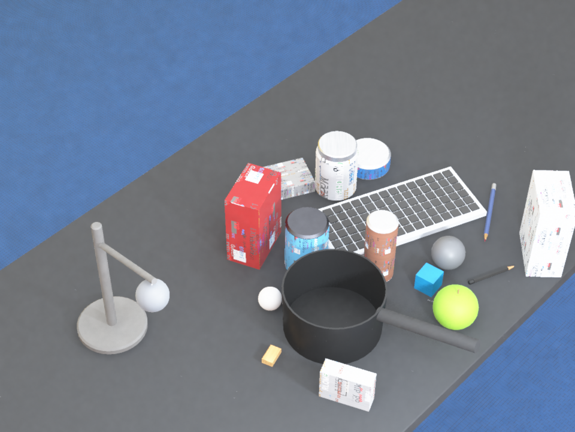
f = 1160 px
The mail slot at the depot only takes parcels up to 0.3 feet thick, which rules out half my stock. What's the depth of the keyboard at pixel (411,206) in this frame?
Roughly 6.9 feet from the viewpoint.
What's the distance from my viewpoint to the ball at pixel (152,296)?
I'd estimate 5.5 feet.
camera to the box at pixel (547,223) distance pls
Depth: 6.2 feet.
